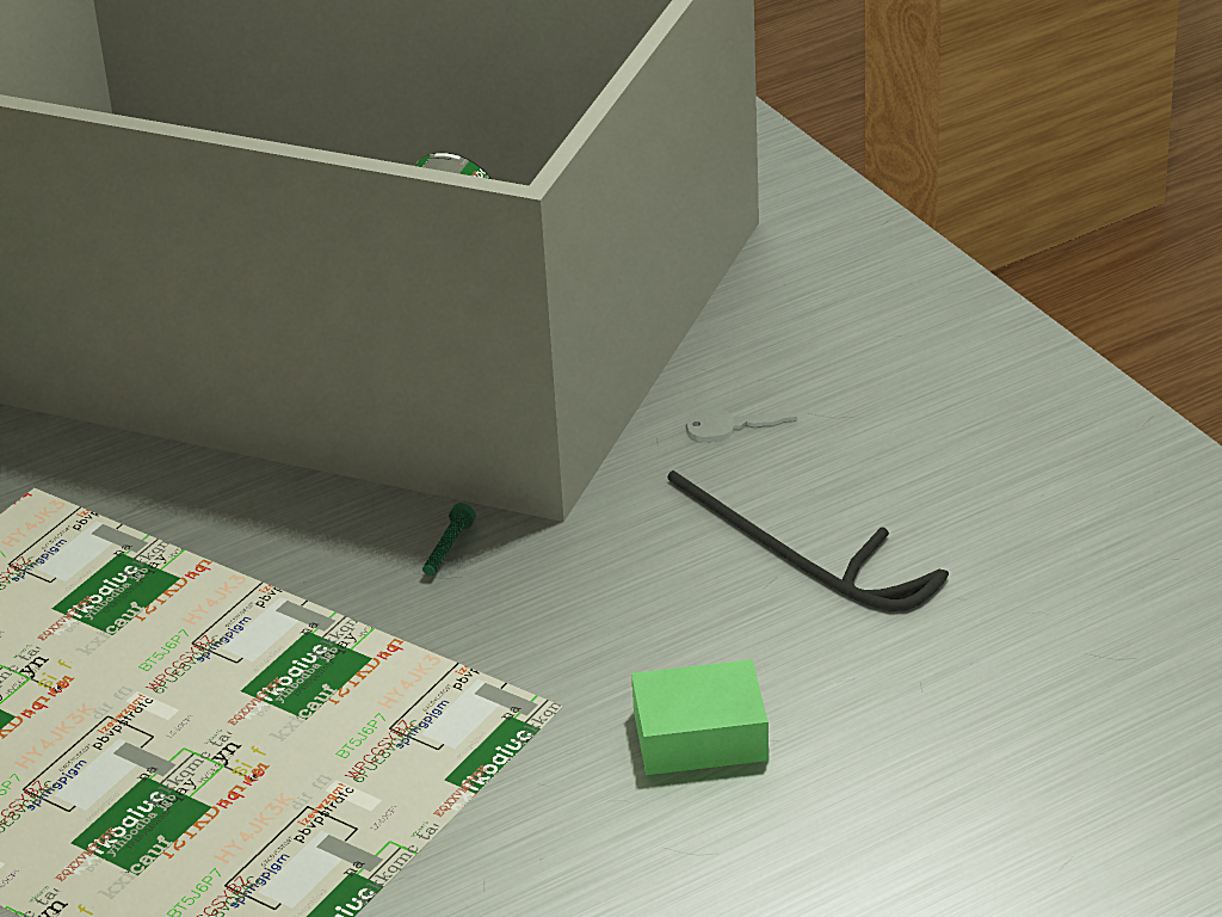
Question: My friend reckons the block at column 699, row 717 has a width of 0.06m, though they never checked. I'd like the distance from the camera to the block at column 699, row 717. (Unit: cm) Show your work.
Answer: True span ≈ 5.2 cm
Edges: (636, 724), (764, 709)
Apparent span = √((764 − 636)² + (724 − 709)²) = 129 px
Focal length ≈ 3110 px
Depth = focal length × true span / apparent span = 3110 × 5.2 / 129 = 125.4 cm
